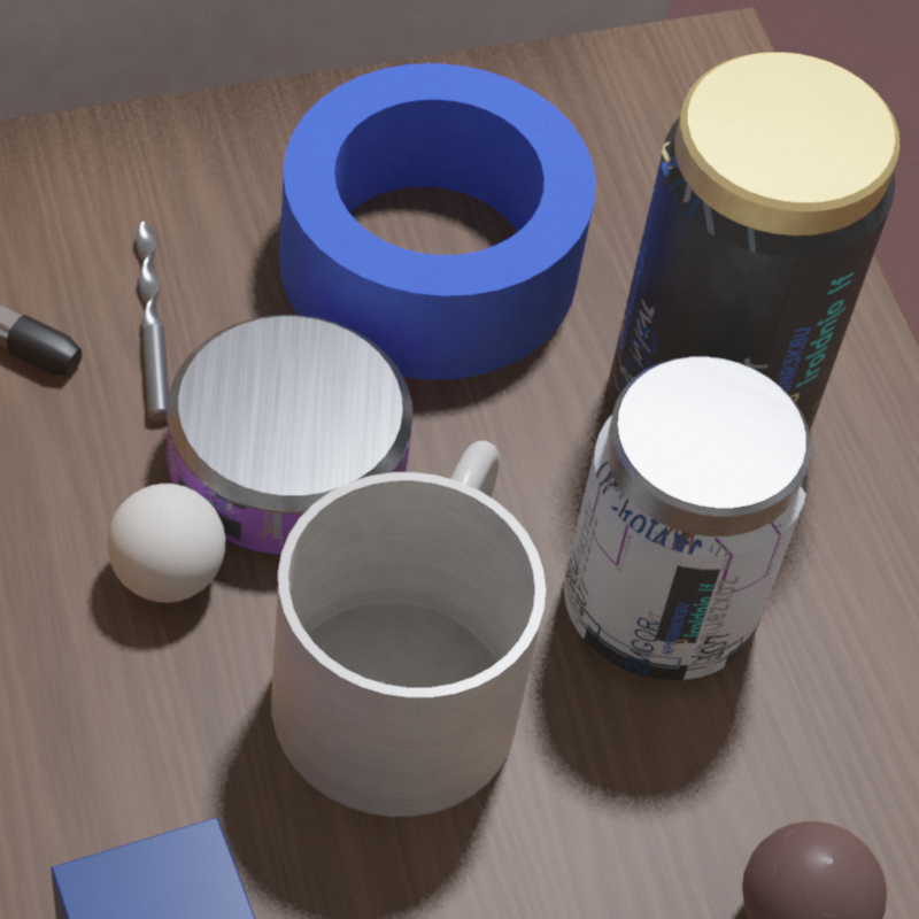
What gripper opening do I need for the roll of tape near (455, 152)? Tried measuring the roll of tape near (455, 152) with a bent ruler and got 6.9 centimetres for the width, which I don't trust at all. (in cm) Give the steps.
Distance ~ 85.1 cm
Opposite edges: (282, 206), (586, 236)
Size in pixels = sqrt((586 - 282)**2 + (236 - 206)**2) = 305 px
Focal length ~ 2380 px
Real size = distance * size in pixels / focal length = 85.1 * 305 / 2380 = 10.9 cm
